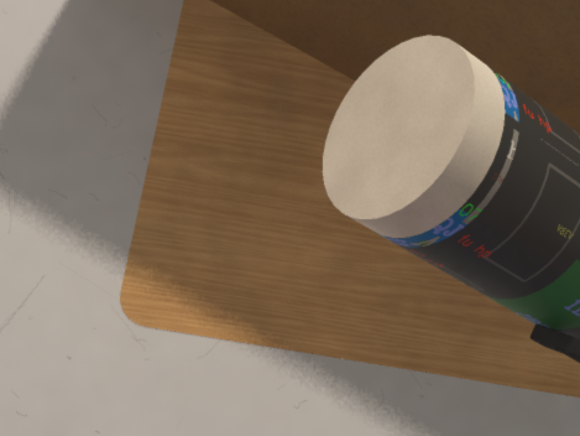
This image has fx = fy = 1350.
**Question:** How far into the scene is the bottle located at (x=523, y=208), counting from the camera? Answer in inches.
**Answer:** 16.7

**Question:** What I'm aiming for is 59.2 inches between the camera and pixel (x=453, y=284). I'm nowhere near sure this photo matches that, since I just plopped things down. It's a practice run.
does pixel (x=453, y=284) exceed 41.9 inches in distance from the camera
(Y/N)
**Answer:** N

